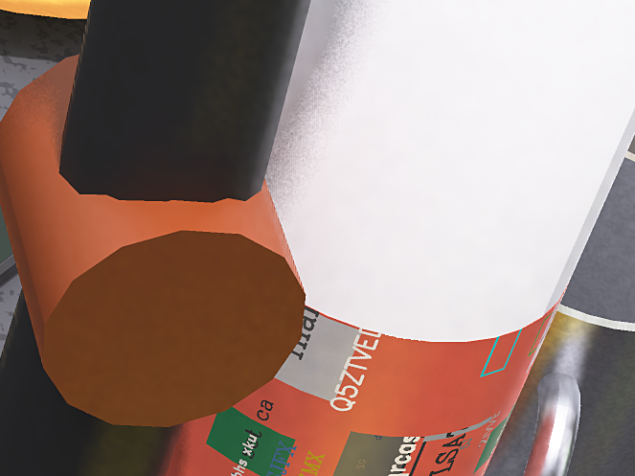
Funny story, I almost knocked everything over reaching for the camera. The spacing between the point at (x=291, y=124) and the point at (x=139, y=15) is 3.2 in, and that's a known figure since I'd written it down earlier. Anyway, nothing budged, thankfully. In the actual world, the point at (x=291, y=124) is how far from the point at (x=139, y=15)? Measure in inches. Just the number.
3.2
